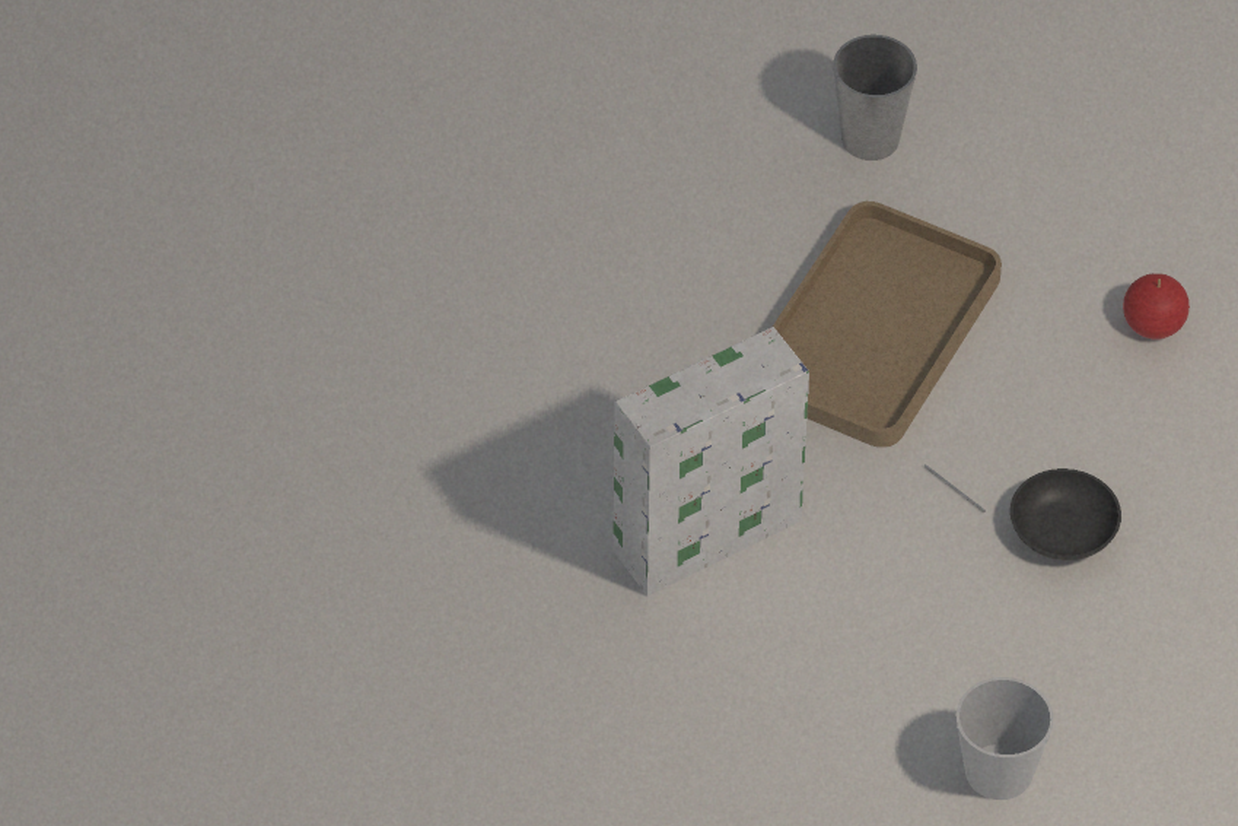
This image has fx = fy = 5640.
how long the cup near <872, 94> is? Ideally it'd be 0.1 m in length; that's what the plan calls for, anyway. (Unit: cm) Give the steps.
Distance ≈ 532.7 cm
Endpoints: (874, 35), (874, 159)
Size in pixels = 159 - 35 = 124 px
True size = distance × size in pixels / focal length = 532.7 × 124 / 5640 = 11.7 cm
